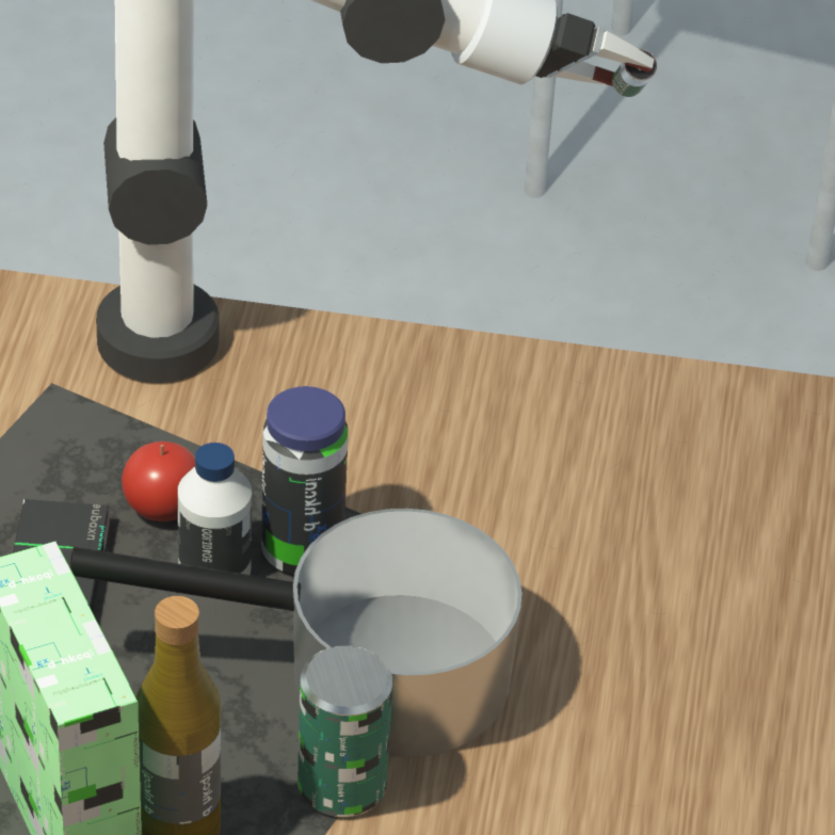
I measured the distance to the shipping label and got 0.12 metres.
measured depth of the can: 2.26 metres
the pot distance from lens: 2.47 metres
